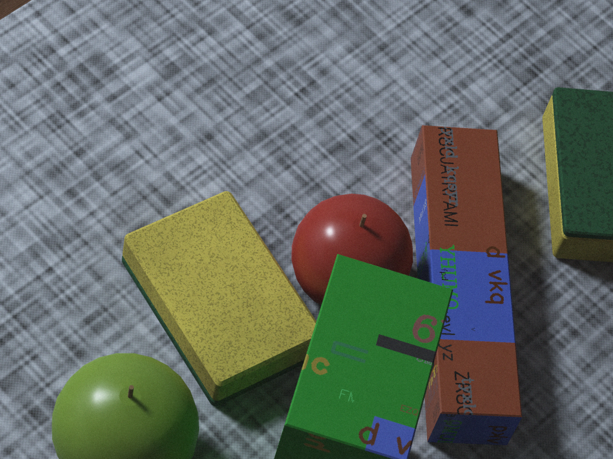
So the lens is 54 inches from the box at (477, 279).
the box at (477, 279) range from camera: 54 inches
